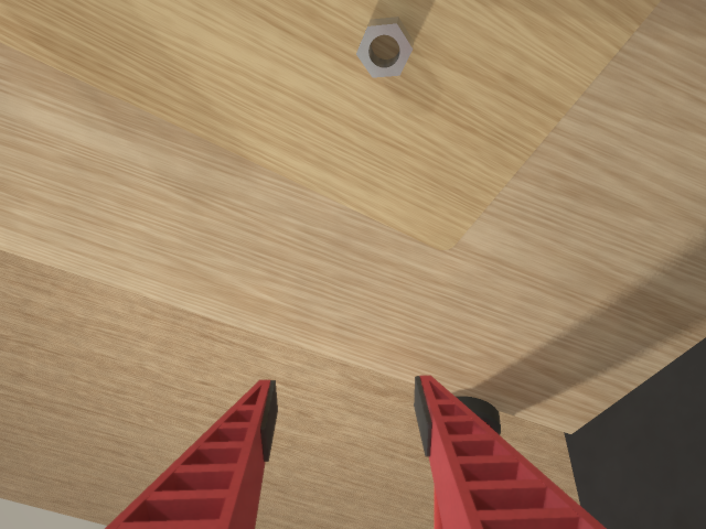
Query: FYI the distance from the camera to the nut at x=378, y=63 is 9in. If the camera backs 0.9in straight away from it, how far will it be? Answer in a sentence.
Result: That comes to 9.9in.
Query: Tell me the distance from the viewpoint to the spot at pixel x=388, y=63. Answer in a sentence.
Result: The depth is 9in.
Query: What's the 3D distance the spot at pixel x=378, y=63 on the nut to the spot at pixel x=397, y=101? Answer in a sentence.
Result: I get 1in.
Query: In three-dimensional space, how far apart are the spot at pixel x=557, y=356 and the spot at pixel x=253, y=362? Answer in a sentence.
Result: I get 49.9in.
